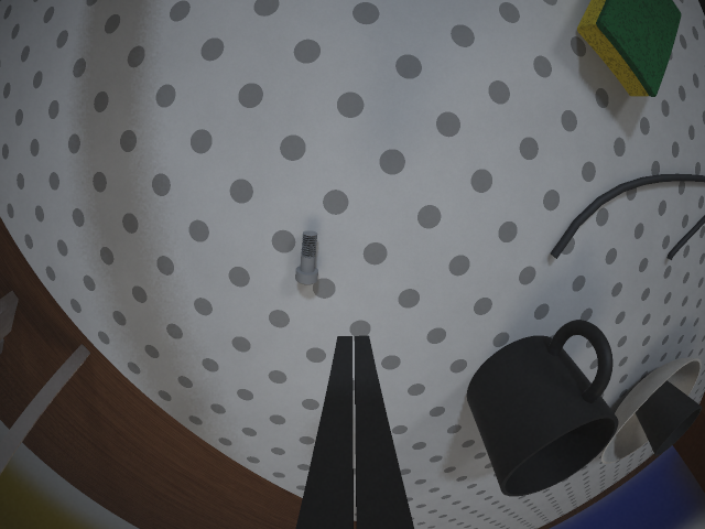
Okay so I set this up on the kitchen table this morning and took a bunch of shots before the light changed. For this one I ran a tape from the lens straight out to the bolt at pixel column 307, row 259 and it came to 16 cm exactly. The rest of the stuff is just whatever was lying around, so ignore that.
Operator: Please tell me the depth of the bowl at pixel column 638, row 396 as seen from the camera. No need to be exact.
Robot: The depth is 21 cm.
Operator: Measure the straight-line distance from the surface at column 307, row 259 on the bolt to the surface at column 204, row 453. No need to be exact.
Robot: I get 159 cm.
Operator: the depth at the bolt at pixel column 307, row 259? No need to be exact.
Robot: It's 16 cm away.
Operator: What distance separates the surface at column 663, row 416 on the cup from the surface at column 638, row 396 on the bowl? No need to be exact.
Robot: It comes to 5 cm.
